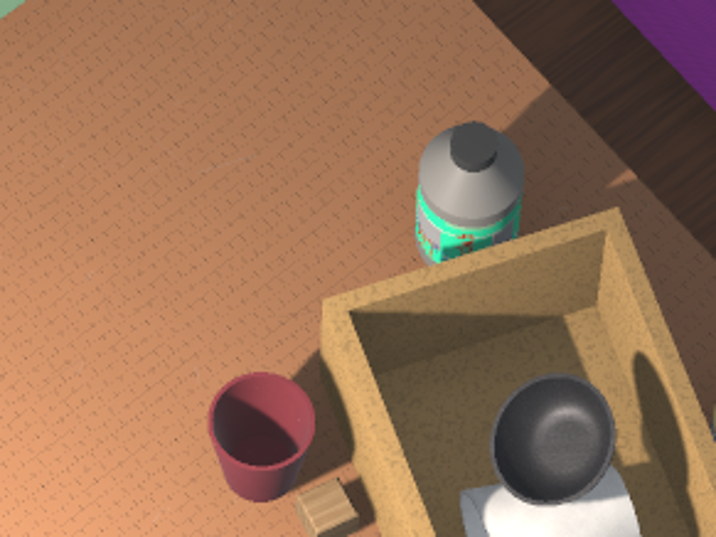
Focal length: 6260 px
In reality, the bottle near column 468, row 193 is 0.2 ft wide.
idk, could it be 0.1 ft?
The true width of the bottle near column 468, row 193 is 0.2 ft.
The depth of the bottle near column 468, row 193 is 13.1 ft.
